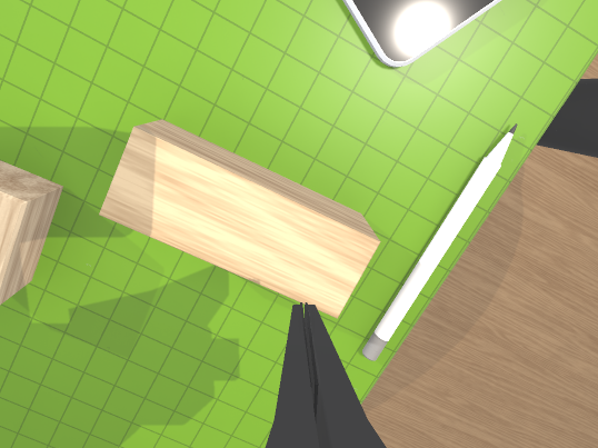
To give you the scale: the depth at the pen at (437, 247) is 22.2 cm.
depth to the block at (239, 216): 17.5 cm
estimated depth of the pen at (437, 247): 22.2 cm
